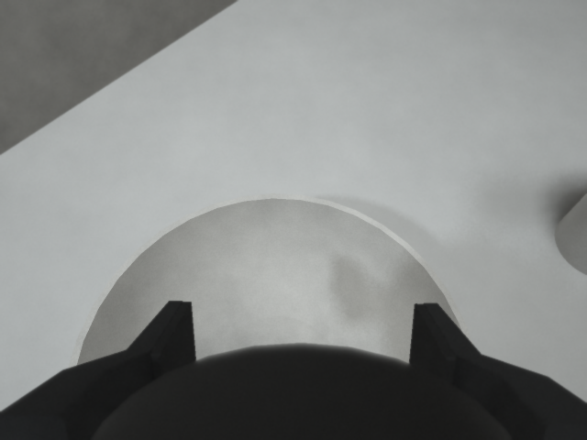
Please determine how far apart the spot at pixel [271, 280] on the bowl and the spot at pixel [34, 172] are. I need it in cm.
17.8 centimeters

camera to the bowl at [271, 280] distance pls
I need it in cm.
22.1 centimeters

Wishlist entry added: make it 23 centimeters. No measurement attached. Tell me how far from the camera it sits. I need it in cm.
22.1 centimeters

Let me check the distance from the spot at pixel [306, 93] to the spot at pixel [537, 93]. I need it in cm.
19.2 centimeters

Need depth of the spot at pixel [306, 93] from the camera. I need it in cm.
31 centimeters

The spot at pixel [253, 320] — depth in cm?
21.7 centimeters

